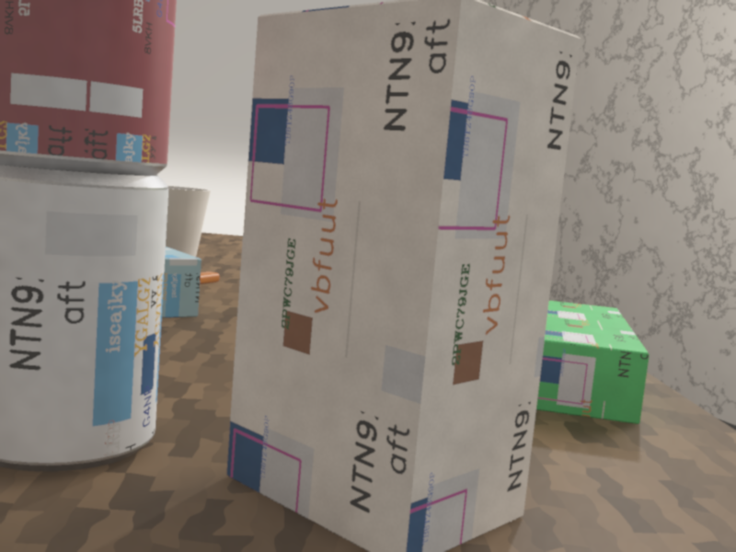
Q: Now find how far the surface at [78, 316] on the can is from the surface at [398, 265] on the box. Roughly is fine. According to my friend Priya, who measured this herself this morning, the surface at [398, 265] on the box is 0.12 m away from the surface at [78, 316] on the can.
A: 0.12 m
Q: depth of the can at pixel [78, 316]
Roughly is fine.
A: about 0.28 m
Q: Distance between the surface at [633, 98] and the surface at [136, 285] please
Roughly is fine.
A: about 3.92 m
